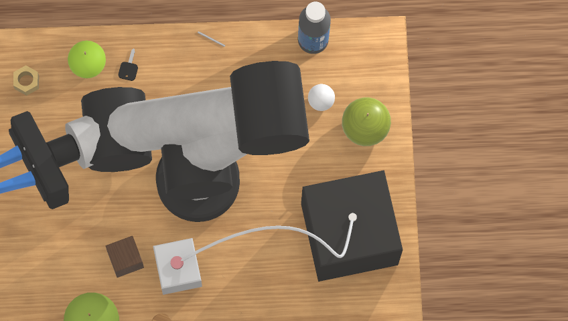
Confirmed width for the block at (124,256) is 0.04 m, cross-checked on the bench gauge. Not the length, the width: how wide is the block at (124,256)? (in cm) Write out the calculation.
Actual span = 4.0 cm (from the question)
Answer: 4.0 cm
